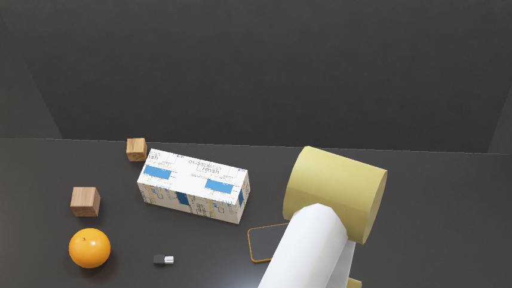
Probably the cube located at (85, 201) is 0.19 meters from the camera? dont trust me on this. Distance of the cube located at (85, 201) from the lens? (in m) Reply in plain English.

The depth of the cube located at (85, 201) is 1.46 meters.

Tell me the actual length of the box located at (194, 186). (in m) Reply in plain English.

The longest visible dimension of the box located at (194, 186) is 0.2 meters.

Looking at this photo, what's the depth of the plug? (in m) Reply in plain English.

Measured from the camera, the plug is 1.44 meters away.

